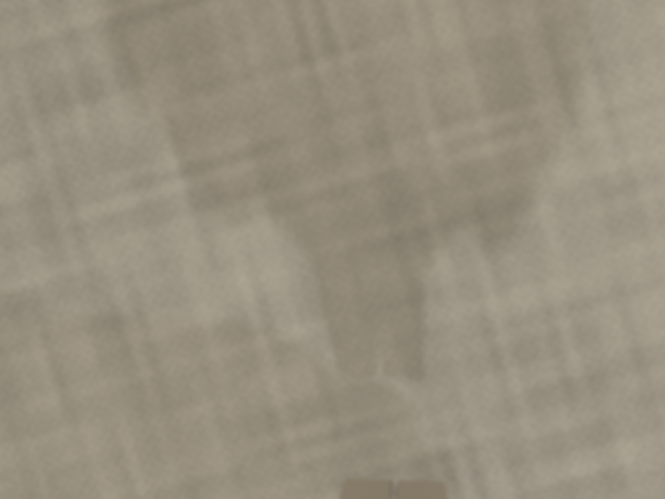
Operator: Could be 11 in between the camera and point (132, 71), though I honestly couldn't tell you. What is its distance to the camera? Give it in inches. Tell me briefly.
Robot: Looks like 5.7 in.
